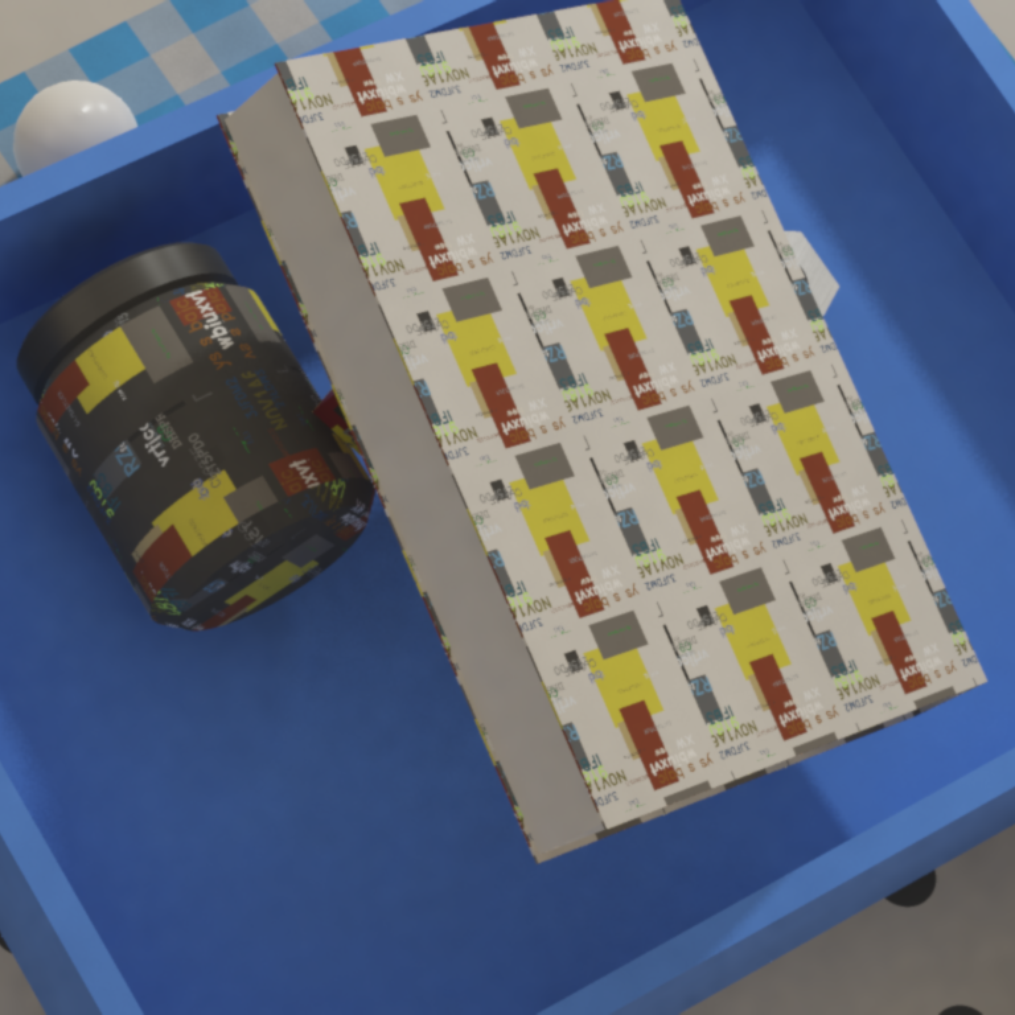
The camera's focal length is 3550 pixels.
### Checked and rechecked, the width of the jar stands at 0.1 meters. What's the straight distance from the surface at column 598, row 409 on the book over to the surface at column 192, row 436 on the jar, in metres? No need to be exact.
0.16 meters

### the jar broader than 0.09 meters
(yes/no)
yes

